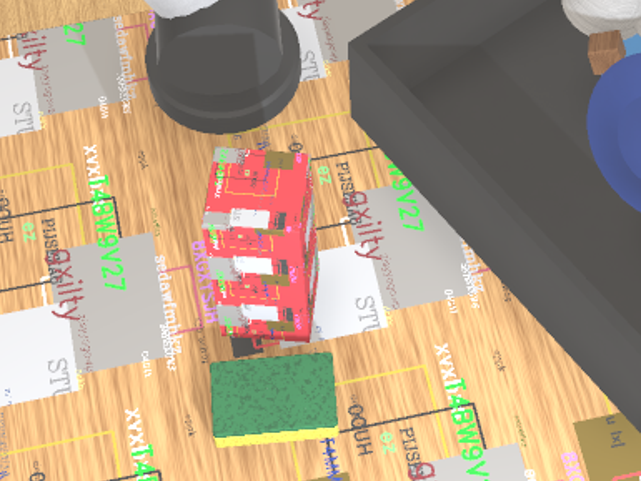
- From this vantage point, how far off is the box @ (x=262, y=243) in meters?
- Somewhere near 1.46 m.
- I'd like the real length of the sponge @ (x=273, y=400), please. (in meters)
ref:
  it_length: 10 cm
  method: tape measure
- 0.1 m end to end.
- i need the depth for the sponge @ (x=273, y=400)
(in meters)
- It's 1.53 m away.
